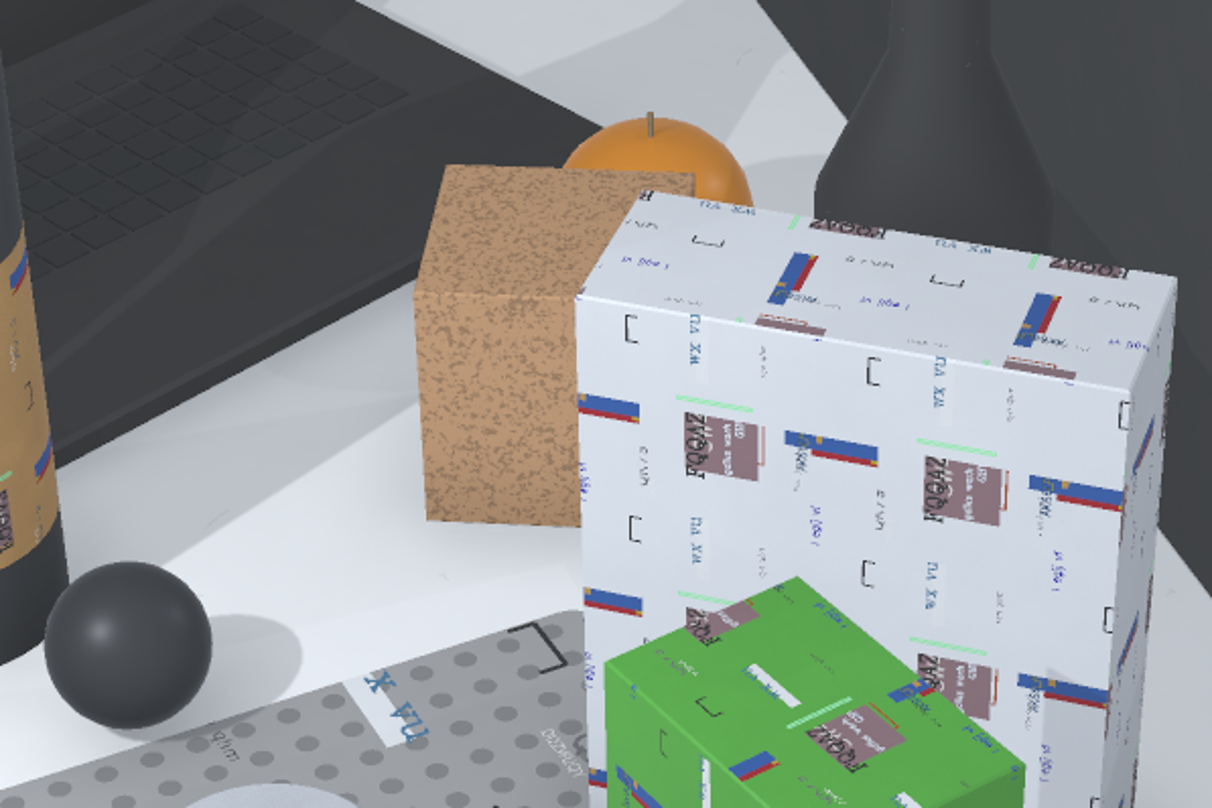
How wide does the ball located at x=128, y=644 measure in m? 0.056
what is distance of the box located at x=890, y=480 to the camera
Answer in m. 1.12
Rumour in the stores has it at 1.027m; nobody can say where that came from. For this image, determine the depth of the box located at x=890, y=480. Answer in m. 1.12
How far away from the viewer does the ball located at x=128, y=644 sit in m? 1.26
